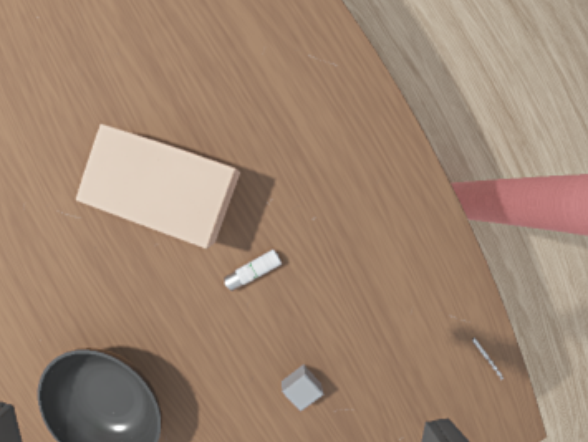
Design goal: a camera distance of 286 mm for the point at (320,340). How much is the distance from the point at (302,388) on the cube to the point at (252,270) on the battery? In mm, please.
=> 112
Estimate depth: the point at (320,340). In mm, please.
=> 378
